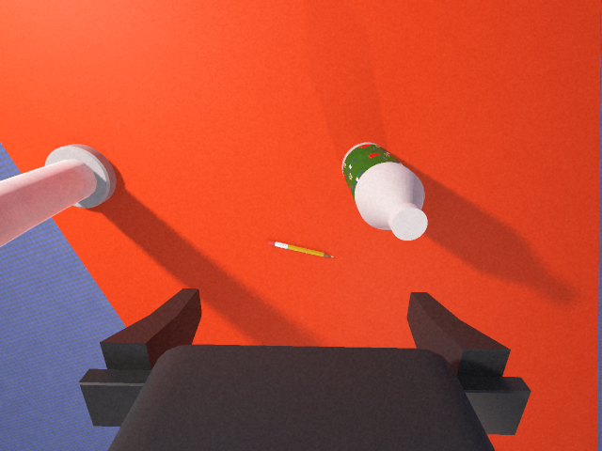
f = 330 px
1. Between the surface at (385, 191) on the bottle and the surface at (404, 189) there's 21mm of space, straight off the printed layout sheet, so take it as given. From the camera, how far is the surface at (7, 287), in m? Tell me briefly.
Depth: 1.845 metres.
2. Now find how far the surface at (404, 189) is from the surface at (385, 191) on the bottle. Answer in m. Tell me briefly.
Straight line: 0.021 metres.
